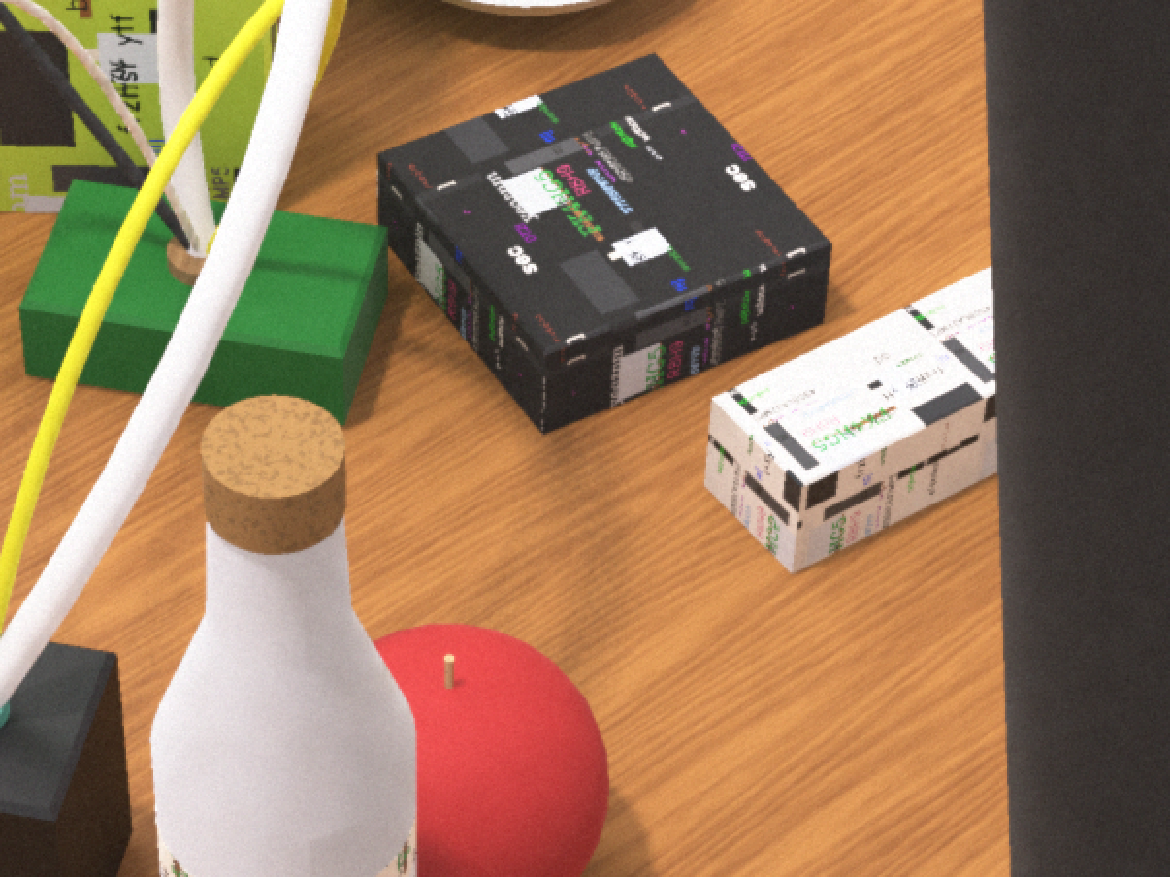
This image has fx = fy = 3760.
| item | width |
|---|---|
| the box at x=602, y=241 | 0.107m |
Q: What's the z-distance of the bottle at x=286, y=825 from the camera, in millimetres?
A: 829 mm
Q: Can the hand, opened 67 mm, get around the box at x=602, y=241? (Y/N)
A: N
